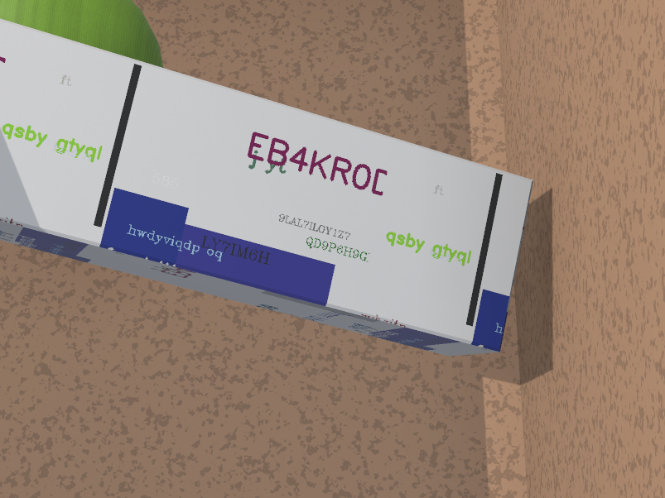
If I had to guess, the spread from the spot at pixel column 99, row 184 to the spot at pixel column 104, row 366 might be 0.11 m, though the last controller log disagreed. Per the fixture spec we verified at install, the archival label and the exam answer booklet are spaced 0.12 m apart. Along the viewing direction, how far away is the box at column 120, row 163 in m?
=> Approximately 0.319 m.
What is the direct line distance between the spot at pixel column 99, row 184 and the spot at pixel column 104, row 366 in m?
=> Approximately 0.12 m.
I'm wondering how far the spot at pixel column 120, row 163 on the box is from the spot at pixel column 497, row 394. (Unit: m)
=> Approximately 0.162 m.
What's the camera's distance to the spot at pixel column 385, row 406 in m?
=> Approximately 0.418 m.
